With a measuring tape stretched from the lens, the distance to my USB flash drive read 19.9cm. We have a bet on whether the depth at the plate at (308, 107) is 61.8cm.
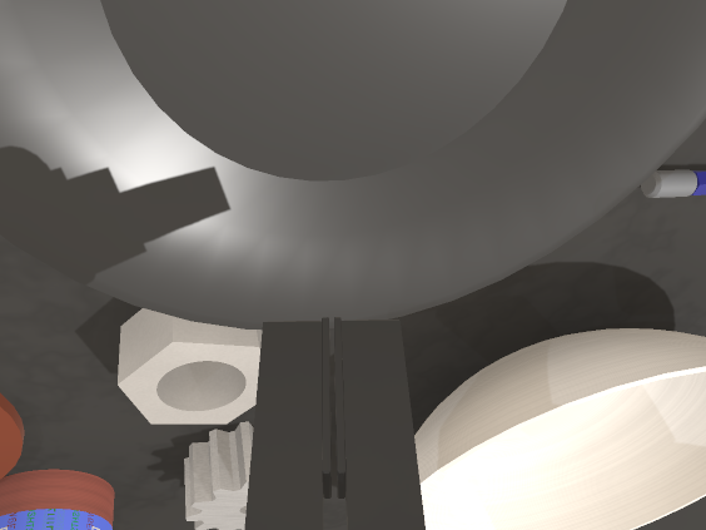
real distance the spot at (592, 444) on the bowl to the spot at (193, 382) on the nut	20cm
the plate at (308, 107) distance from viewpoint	12.2cm
